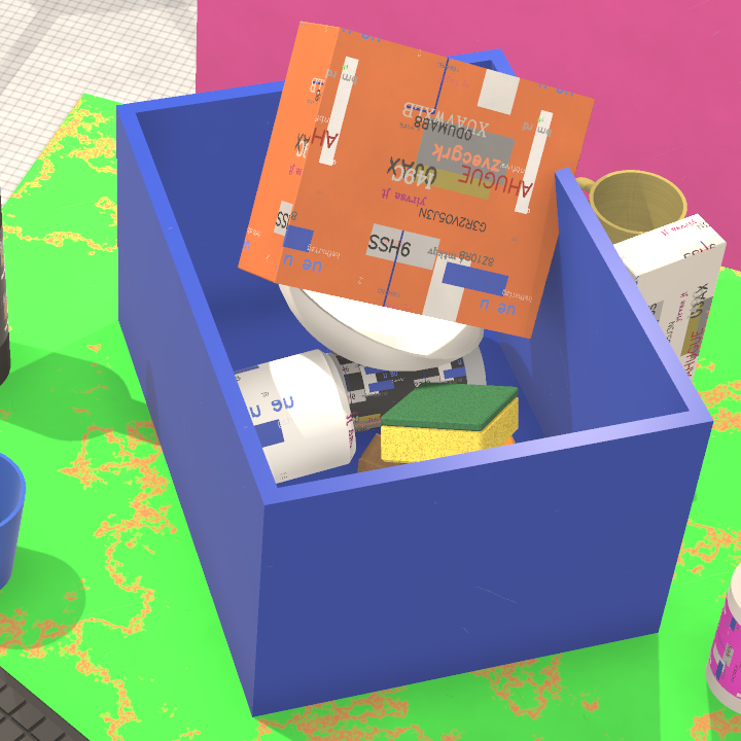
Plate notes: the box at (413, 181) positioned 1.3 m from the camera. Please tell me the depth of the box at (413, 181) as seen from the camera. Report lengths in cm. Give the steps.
Distance = 130.0 cm, as given
No estimate is needed, so the answer is 130.0 cm.
